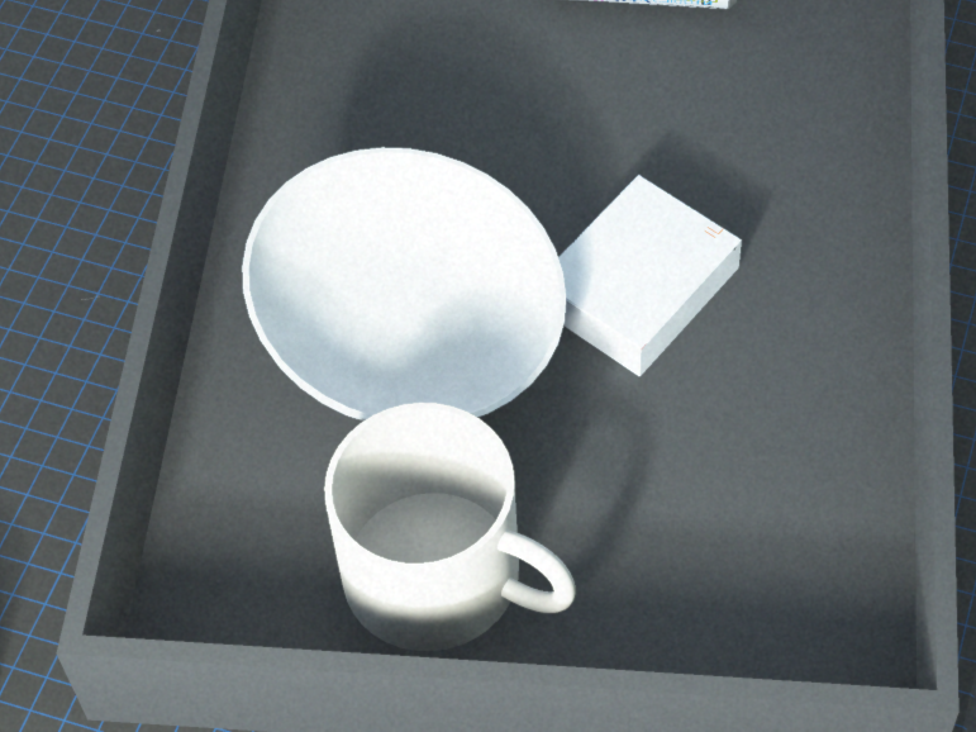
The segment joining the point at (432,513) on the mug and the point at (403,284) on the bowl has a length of 12.2 centimetres.
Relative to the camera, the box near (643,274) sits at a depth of 115.2 centimetres.
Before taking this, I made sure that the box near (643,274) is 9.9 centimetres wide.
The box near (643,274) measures 9.9 centimetres across.
